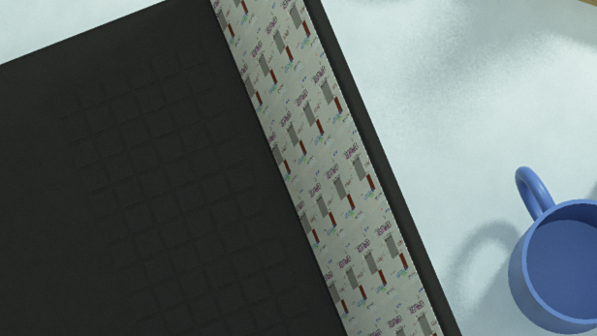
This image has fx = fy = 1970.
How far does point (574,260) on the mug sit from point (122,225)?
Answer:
I'd say 12.4 inches.
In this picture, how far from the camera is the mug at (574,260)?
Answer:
I'd estimate 54.1 inches.
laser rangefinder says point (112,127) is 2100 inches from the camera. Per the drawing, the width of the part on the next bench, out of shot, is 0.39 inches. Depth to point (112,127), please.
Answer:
That 2100 inches doesn't fit this picture. I'd estimate 54.4 inches.
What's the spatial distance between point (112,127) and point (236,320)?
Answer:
Around 6.4 inches, point to point.
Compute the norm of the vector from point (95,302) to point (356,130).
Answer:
Somewhere around 10.7 inches.
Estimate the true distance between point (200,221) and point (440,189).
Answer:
It comes to 6.7 inches.
